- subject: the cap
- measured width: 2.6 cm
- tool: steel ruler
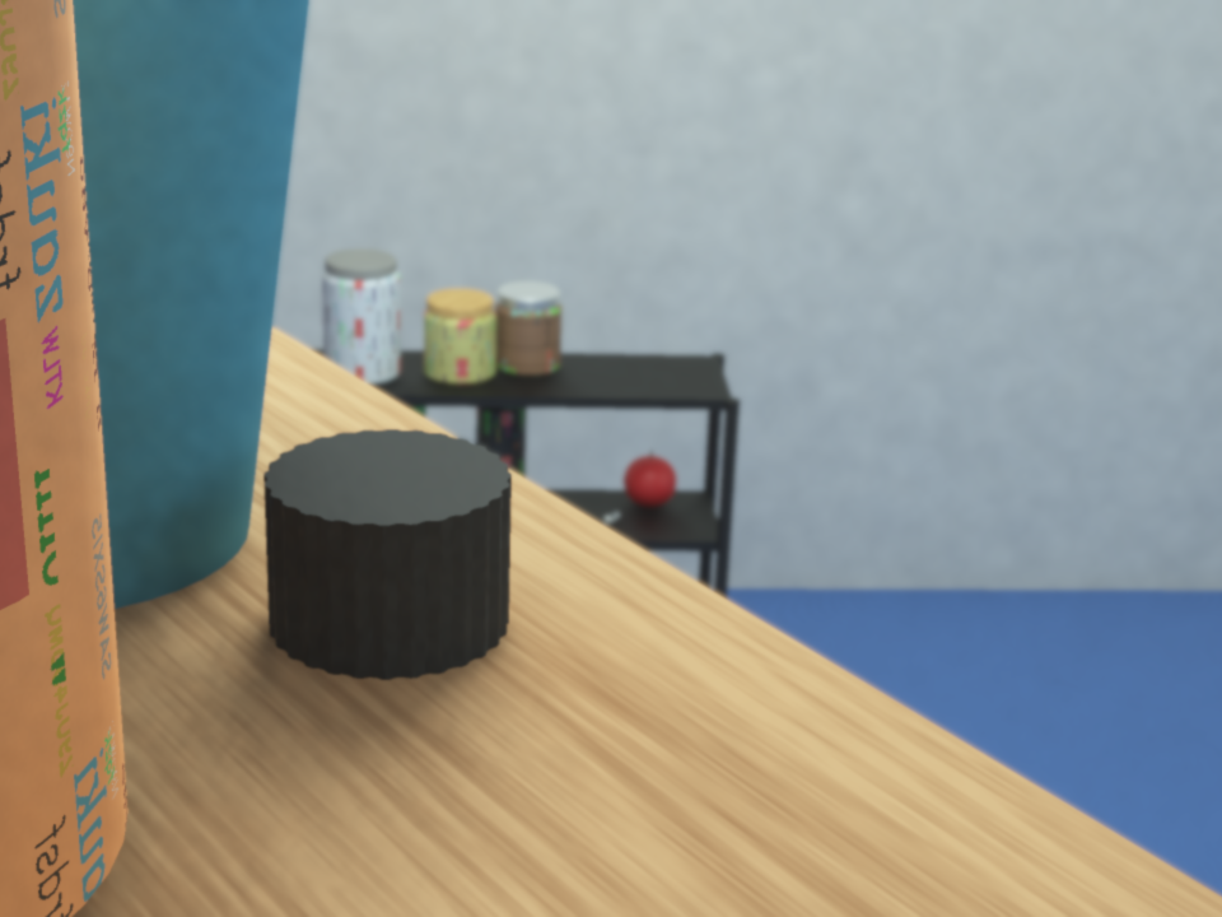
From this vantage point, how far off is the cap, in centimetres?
roughly 20.3 cm
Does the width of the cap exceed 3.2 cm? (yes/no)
no
